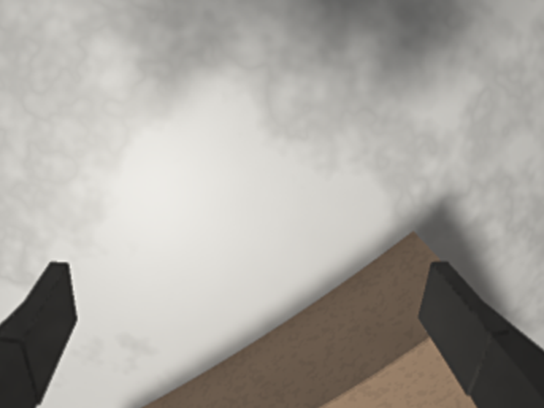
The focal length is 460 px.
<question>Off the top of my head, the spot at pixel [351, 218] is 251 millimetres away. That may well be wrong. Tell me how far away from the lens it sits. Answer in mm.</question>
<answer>234</answer>
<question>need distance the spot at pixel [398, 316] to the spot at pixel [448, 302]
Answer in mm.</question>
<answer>99</answer>
